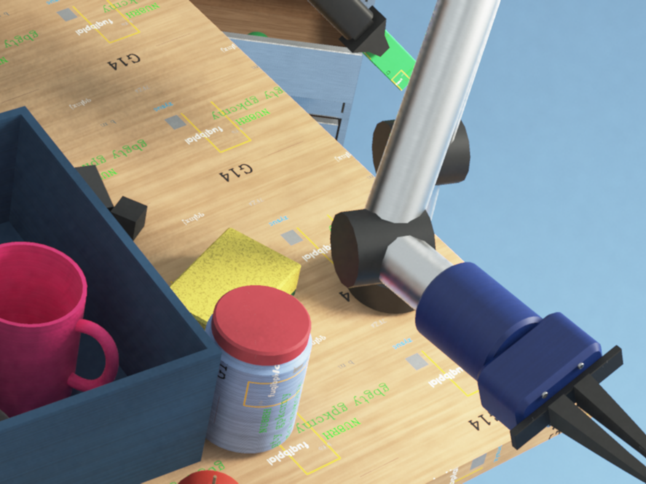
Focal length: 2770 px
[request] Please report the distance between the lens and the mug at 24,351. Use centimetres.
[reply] 206
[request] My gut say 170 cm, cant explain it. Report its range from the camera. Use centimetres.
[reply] 206
